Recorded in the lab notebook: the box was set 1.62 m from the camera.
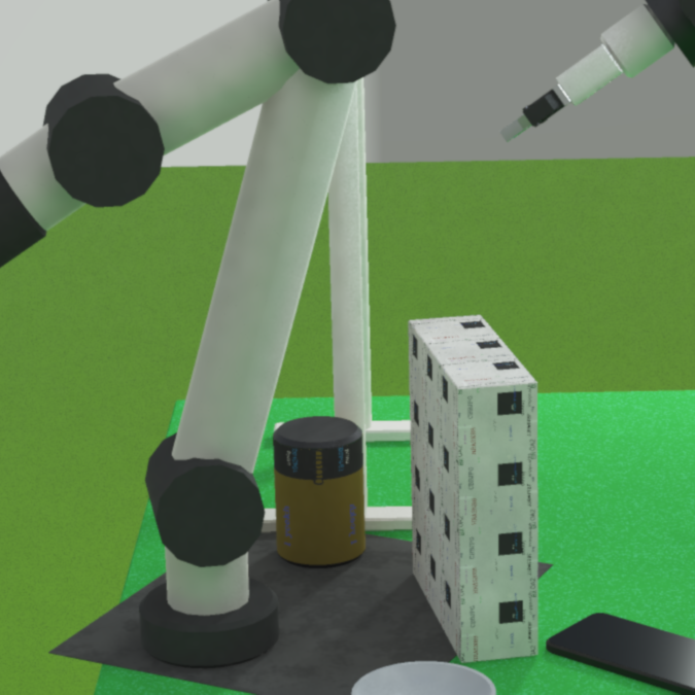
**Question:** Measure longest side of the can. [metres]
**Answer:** The true length of the can, not its pixel size, is 0.12 m.

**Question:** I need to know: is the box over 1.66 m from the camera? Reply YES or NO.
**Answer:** NO

